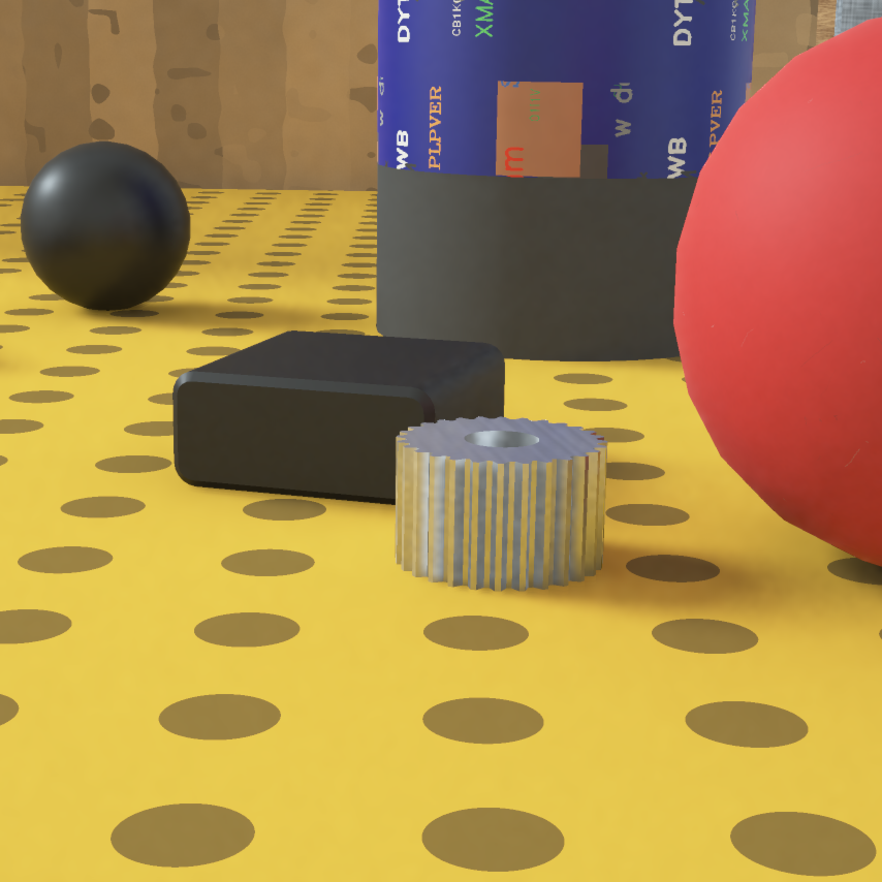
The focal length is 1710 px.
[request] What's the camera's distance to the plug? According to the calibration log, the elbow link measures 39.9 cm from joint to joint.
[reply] around 25.4 cm
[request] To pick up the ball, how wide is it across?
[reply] around 4.2 cm
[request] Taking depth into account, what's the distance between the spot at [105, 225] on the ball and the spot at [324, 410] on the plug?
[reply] around 17.9 cm
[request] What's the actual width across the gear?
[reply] around 2.7 cm
